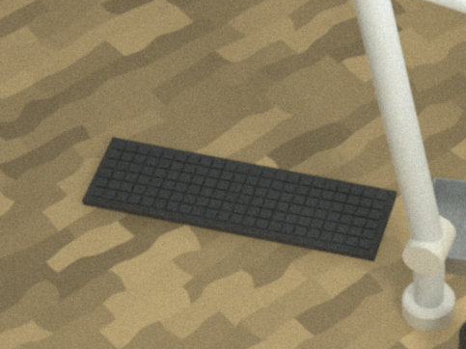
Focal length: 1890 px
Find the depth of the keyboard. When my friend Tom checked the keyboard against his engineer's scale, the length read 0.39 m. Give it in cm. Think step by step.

Real size = 39.0 cm (from the question)
Opposite edges: (96, 171), (385, 226)
Size in pixels = √((385 - 96)² + (226 - 171)²) = 294 px
Depth = focal length × real size / size in pixels = 1890 × 39.0 / 294 = 250.7 cm
